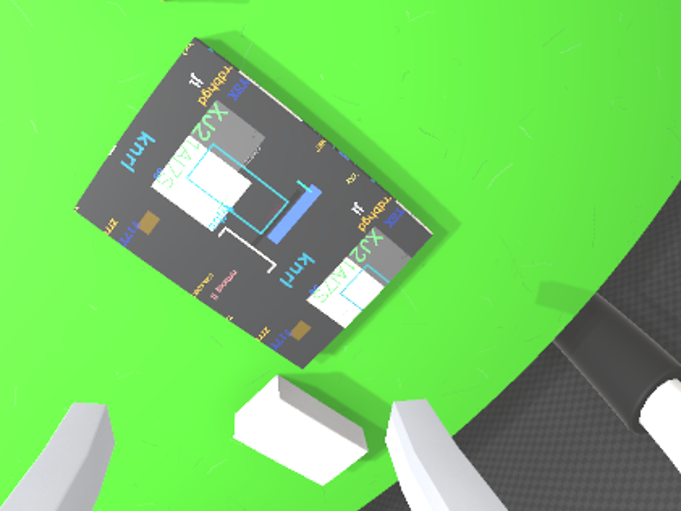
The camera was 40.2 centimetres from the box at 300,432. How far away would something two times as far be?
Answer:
That would be 80.4 centimetres.
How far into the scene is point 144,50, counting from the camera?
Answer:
The camera is 29.6 centimetres from point 144,50.
